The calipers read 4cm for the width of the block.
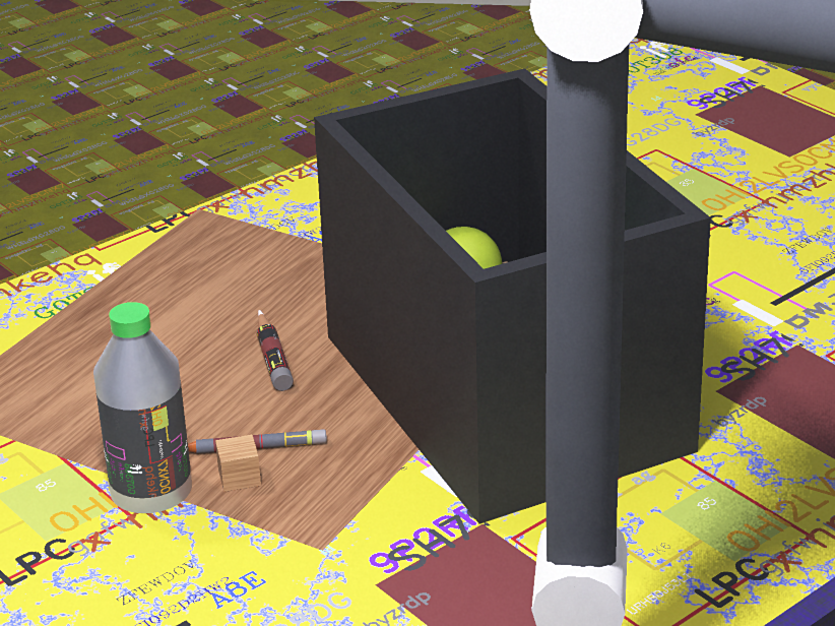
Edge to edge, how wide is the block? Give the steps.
Actual size ≈ 4.0 cm, as given
There's nothing to calculate: the width is 4.0 cm.
